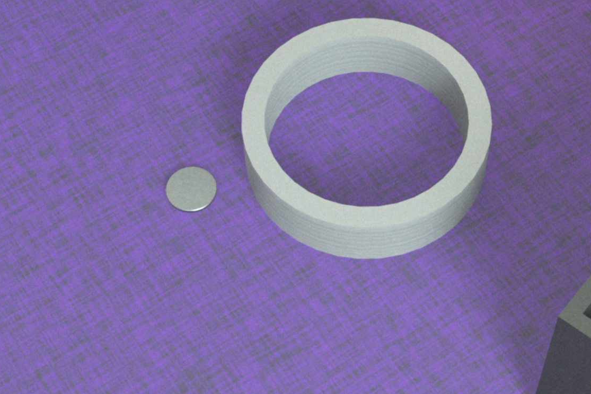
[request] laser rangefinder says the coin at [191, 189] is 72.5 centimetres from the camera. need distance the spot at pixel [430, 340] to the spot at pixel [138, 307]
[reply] 14 centimetres
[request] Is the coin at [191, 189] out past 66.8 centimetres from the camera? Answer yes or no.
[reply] Yes.
